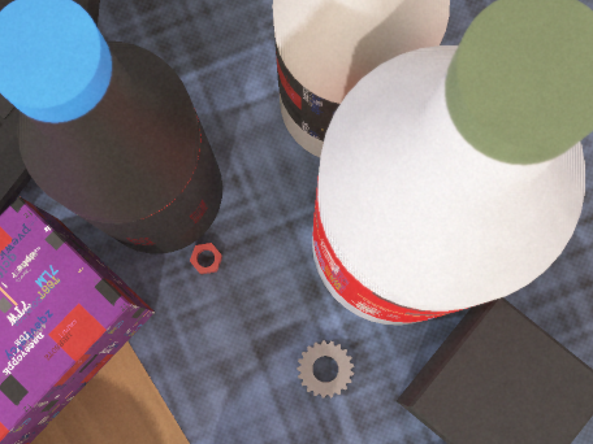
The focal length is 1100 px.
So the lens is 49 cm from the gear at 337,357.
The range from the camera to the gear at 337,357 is 49 cm.
